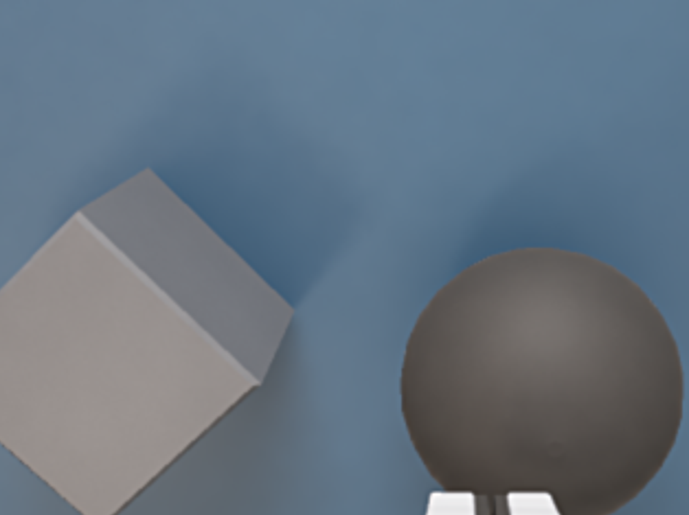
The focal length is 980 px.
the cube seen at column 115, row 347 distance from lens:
0.185m
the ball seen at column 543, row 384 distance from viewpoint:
0.17m
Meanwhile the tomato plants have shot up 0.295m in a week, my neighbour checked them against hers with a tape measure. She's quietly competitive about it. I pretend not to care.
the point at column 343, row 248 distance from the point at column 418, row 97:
0.038m
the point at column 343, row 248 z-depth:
0.223m
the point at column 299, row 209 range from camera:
0.222m
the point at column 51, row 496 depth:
0.247m
